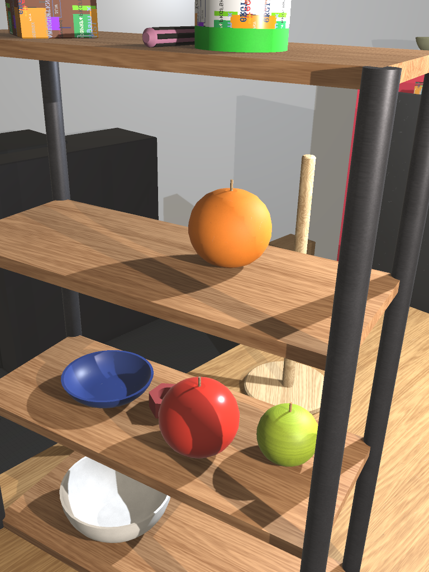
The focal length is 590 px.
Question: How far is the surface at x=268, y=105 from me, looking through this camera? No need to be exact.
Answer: around 113 inches

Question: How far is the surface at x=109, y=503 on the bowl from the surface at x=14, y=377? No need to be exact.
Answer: around 9 inches

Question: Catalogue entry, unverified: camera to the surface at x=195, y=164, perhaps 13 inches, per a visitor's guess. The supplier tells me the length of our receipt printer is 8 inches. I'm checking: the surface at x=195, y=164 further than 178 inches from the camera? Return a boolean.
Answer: false

